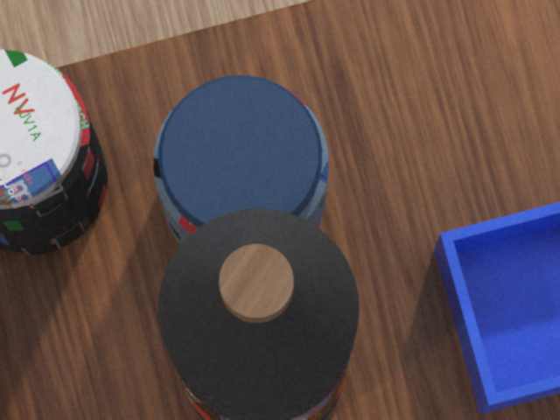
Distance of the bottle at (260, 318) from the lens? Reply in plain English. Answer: The depth is 89.5 cm.
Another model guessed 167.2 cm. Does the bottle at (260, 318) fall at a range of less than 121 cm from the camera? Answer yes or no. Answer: Yes.
